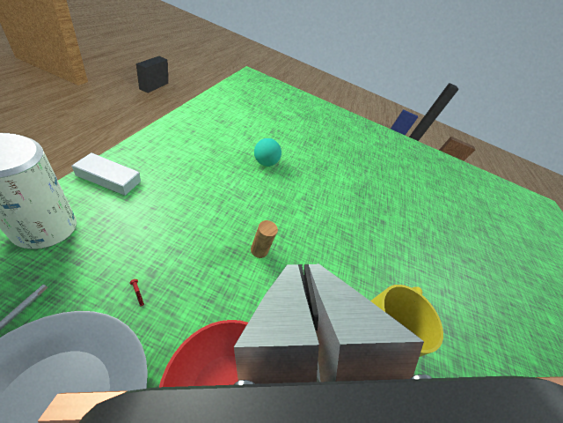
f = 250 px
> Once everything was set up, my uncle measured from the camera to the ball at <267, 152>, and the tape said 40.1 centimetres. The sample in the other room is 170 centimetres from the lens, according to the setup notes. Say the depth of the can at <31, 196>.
20.7 centimetres
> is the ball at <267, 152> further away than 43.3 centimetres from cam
no
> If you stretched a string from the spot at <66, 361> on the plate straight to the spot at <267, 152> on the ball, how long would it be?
32.8 centimetres
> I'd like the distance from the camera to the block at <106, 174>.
30.9 centimetres
